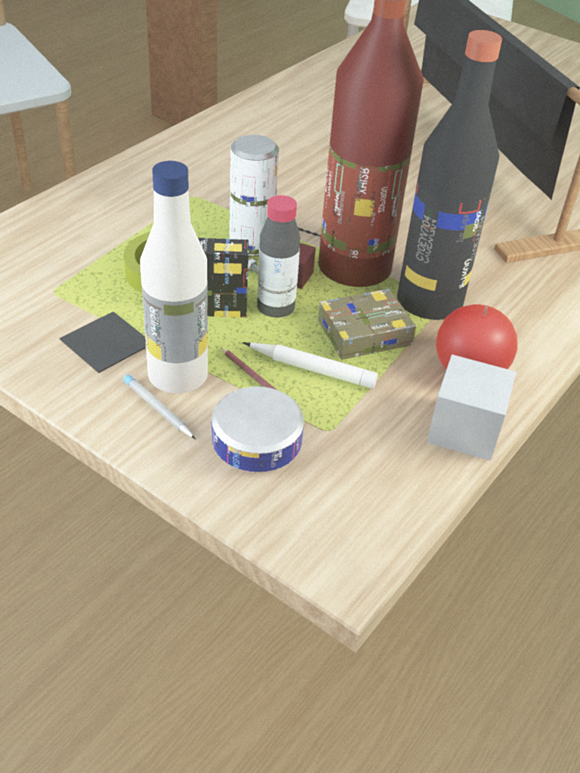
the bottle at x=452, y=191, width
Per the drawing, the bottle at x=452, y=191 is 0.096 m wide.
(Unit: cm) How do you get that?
True size = 9.6 cm, as given
Answer: 9.6 cm
